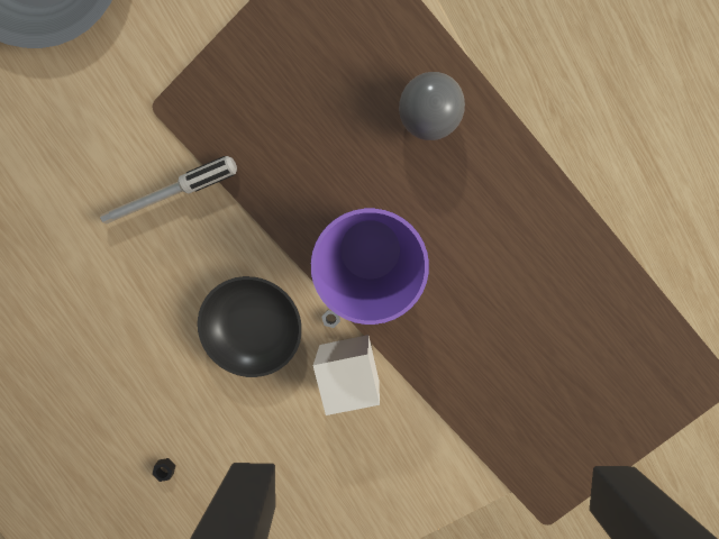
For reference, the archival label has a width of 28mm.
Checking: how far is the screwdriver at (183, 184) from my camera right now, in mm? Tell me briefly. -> Looks like 422mm.
